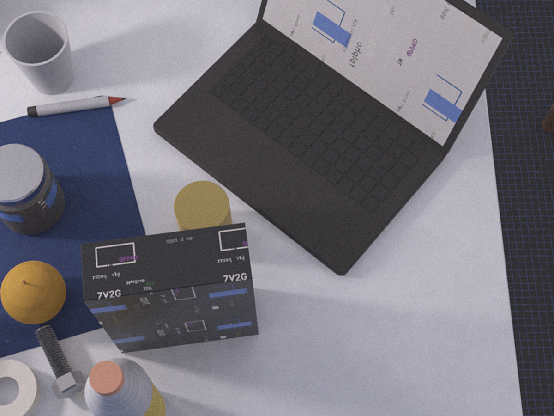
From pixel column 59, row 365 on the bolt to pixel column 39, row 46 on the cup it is 42 centimetres.
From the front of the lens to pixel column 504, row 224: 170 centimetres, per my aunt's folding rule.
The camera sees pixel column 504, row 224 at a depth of 170 centimetres.
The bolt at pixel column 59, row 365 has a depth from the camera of 97 centimetres.
